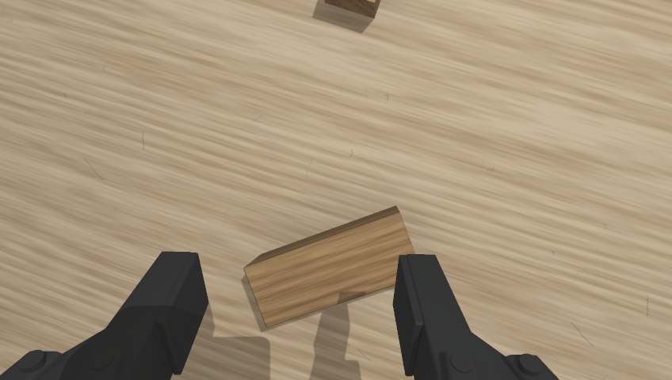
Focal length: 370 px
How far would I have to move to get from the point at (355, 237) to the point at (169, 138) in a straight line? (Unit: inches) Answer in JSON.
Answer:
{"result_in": 5.2}
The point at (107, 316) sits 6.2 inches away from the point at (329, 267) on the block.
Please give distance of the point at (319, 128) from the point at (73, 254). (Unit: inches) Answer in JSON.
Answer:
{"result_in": 7}
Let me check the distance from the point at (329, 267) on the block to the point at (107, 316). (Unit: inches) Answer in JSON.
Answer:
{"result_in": 6.2}
